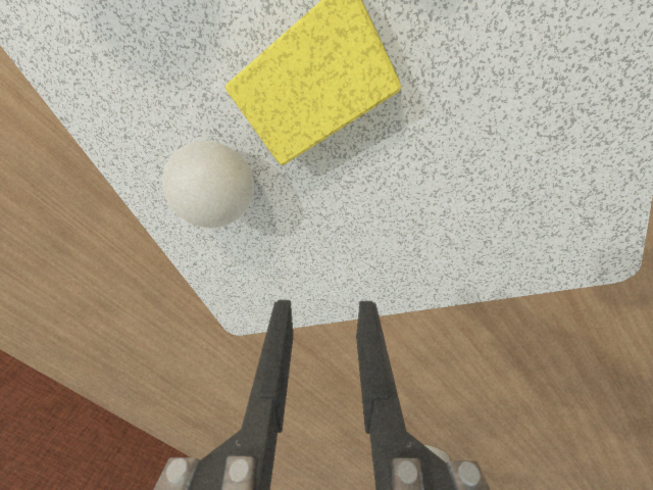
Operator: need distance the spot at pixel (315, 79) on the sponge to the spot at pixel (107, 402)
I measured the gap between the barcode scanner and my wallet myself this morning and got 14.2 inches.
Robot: Approx. 28.4 inches.
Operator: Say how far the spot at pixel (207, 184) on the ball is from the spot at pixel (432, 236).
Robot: Approx. 7.4 inches.
